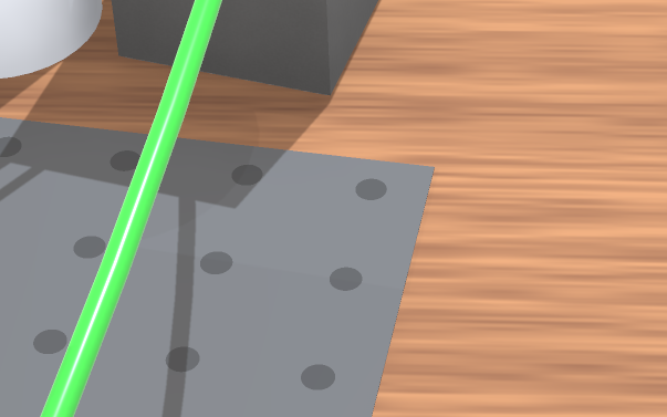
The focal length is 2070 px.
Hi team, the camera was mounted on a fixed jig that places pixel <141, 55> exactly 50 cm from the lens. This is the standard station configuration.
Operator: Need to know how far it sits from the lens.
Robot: 50 cm
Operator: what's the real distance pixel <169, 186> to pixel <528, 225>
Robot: 8.2 cm
